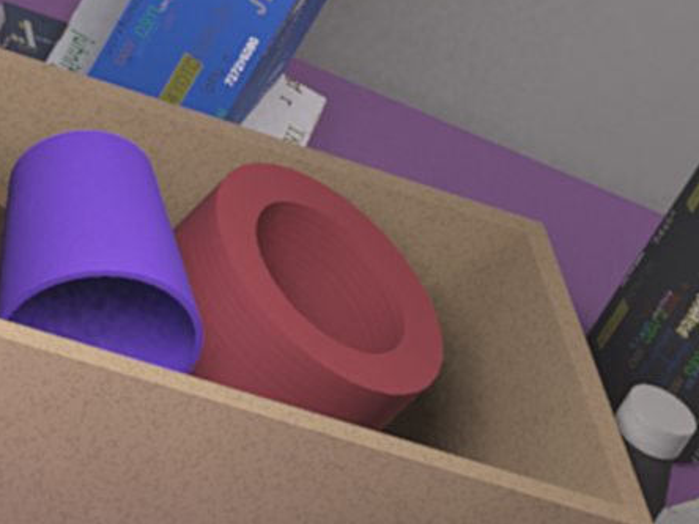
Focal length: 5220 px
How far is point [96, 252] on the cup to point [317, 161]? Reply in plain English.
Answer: It's about 0.2 m.
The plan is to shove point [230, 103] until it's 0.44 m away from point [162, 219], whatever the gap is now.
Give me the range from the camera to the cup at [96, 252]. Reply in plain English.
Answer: The camera is 1.95 m from the cup at [96, 252].
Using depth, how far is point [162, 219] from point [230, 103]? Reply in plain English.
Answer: Estimated: 0.18 m.
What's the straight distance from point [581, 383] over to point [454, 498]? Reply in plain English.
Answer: Straight line: 0.12 m.
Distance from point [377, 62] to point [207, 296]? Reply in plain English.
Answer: Roughly 0.64 m in a straight line.
